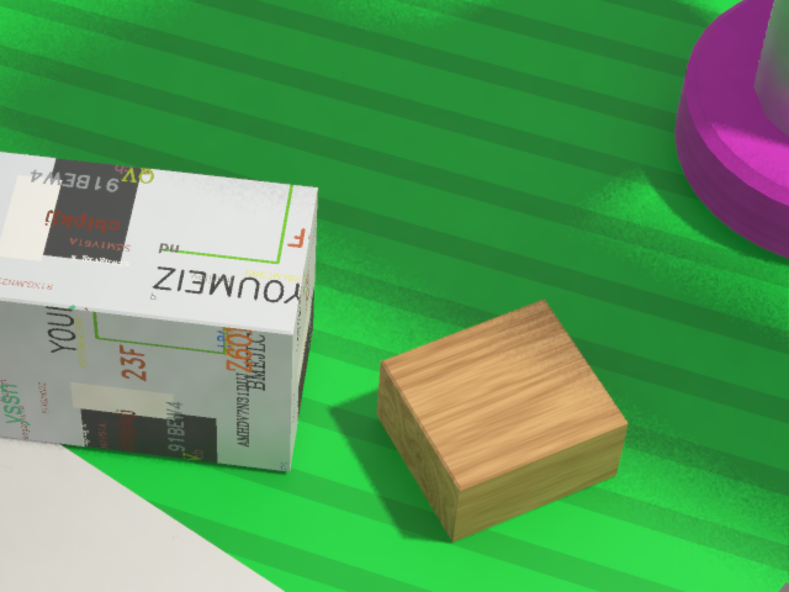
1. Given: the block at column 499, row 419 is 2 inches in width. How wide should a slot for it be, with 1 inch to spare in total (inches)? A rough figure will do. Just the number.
3
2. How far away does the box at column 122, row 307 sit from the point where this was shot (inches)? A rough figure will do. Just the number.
21
